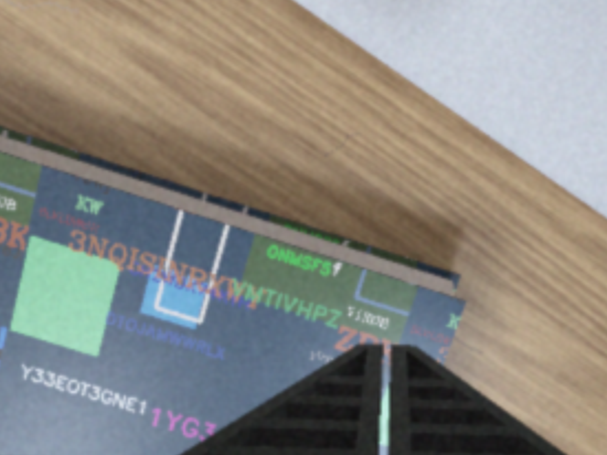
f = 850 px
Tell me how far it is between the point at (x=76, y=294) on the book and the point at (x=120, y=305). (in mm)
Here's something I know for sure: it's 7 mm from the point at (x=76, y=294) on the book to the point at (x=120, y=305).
7 mm
